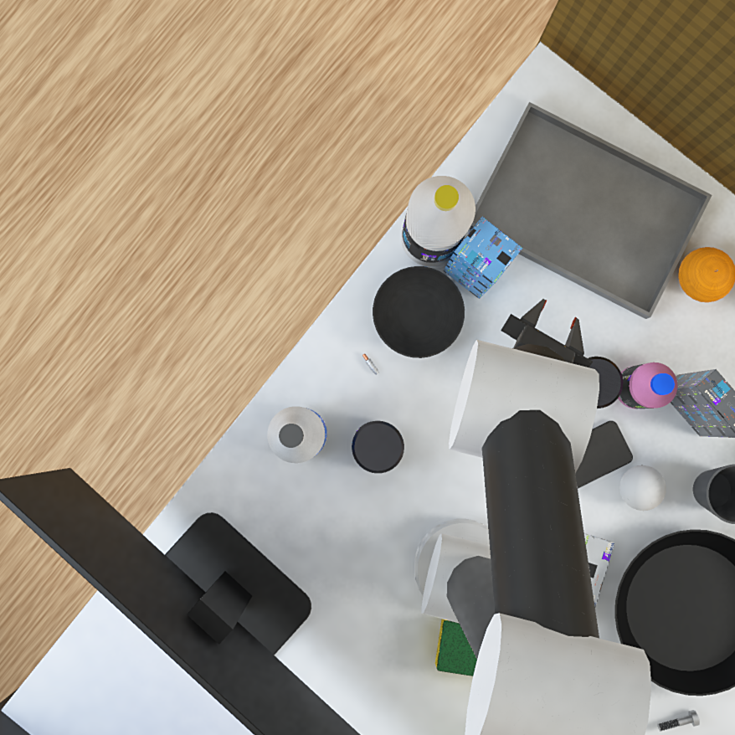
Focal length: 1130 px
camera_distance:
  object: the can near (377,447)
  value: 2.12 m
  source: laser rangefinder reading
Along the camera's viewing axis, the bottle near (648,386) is 2.1 m out.
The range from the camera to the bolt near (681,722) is 2.22 m.
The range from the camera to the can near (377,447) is 2.12 m.
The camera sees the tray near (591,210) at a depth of 2.29 m.
